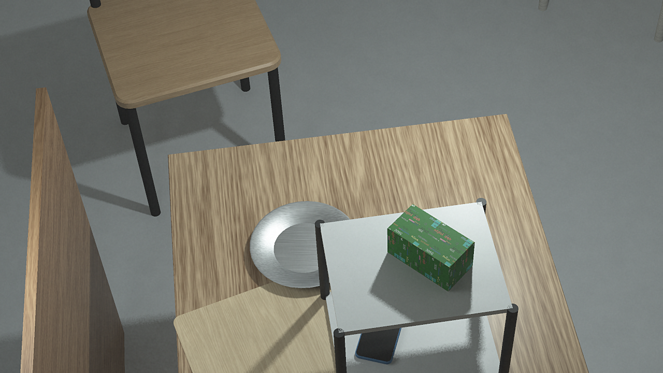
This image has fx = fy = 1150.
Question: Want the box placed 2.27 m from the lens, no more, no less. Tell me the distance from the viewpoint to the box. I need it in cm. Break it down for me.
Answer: Real size ~ 14.9 cm
Edge pixels: (393, 222), (467, 270)
Apparent size = sqrt((467 - 393)**2 + (270 - 222)**2) = 88 px
Distance from the camera = focal length * real size / apparent size = 1150 * 14.9 / 88 = 194.7 cm
